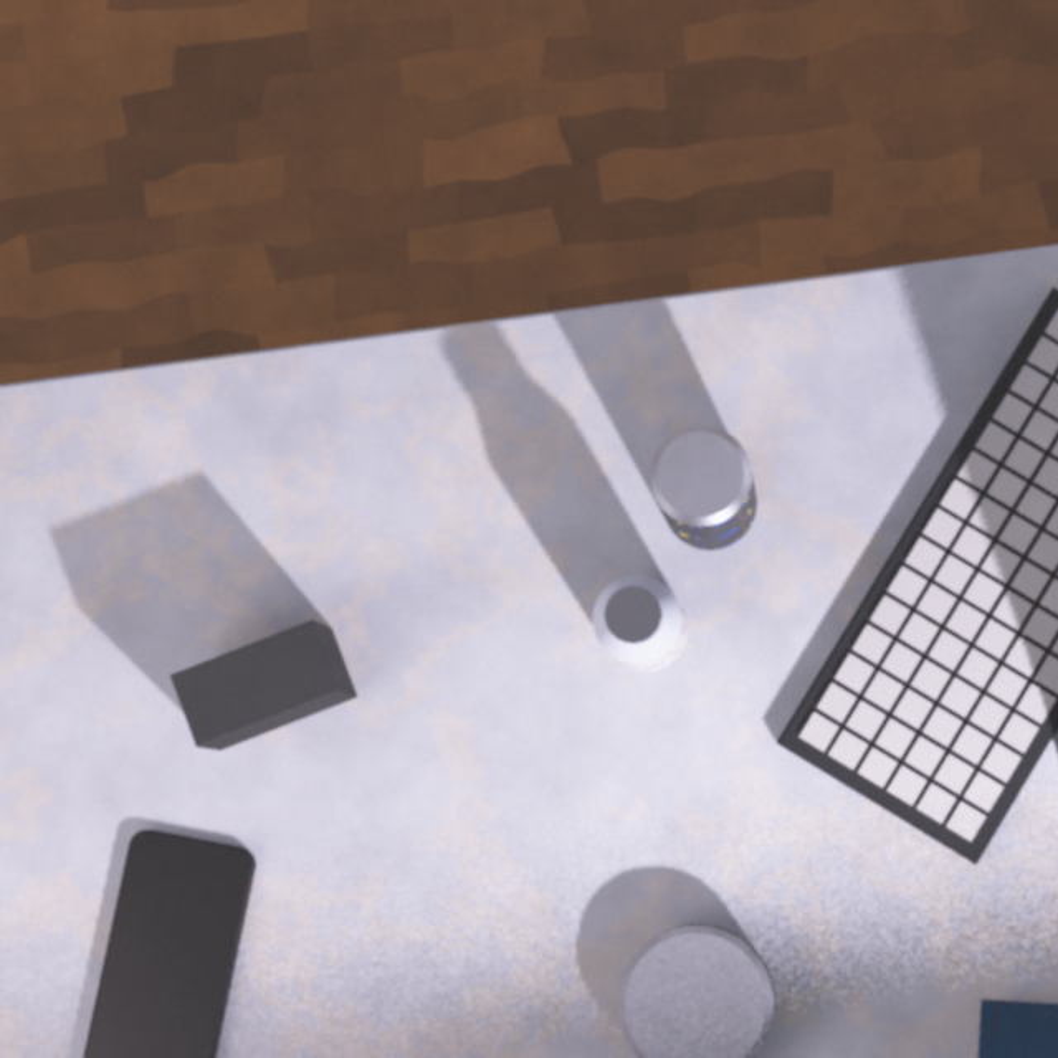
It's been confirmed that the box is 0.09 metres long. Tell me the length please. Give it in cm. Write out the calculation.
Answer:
True size ≈ 9.0 cm (your figure)
So the length is 9.0 cm.
